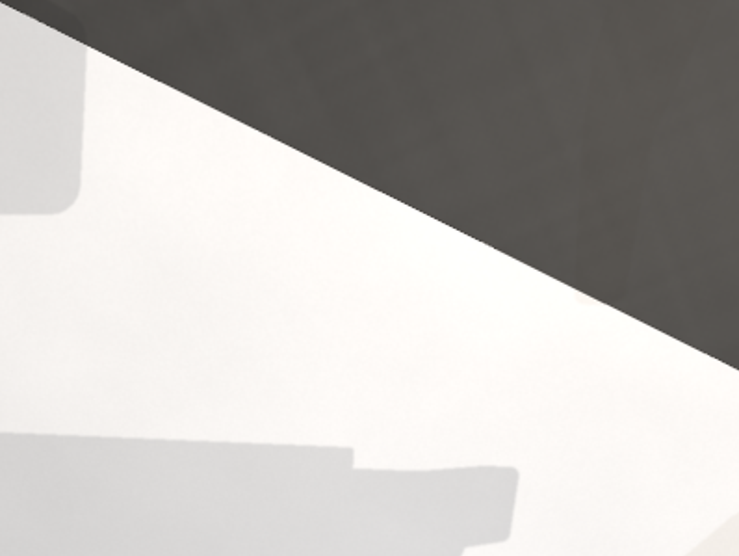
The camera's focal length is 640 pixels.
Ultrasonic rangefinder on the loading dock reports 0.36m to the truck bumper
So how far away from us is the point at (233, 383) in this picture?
The point at (233, 383) has a depth from the camera of 0.12m.
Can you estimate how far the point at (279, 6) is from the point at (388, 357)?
In the real scene, the point at (388, 357) and the point at (279, 6) are separated by 0.06m, point to point.
